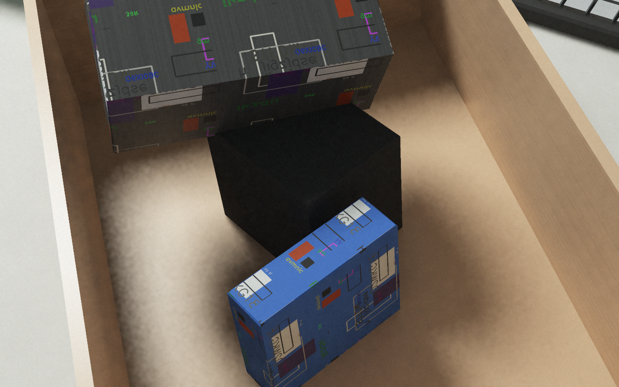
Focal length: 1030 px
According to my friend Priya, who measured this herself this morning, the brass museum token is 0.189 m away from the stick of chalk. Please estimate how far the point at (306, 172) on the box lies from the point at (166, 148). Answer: 0.162 m.
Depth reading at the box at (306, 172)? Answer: 0.54 m.
